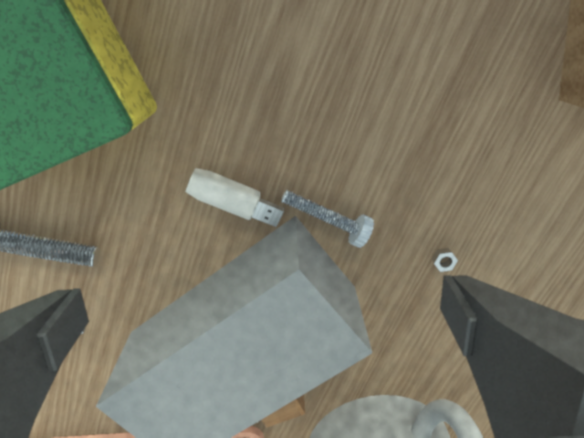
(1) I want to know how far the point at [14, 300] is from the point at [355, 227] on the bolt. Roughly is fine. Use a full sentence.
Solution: The point at [355, 227] on the bolt and the point at [14, 300] are 17 cm apart.
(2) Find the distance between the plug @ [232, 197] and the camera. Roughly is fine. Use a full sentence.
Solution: The range from the camera to the plug @ [232, 197] is 19 cm.
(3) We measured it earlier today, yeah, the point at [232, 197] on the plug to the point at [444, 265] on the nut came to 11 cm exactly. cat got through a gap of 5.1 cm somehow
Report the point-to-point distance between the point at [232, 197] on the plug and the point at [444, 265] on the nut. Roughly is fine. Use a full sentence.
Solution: A straight line from the point at [232, 197] on the plug to the point at [444, 265] on the nut would be 11 cm long.
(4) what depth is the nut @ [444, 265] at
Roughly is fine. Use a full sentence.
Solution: Measured from the camera, the nut @ [444, 265] is 23 cm away.
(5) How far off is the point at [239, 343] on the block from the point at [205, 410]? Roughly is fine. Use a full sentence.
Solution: The straight-line distance between the point at [239, 343] on the block and the point at [205, 410] is 4 cm.
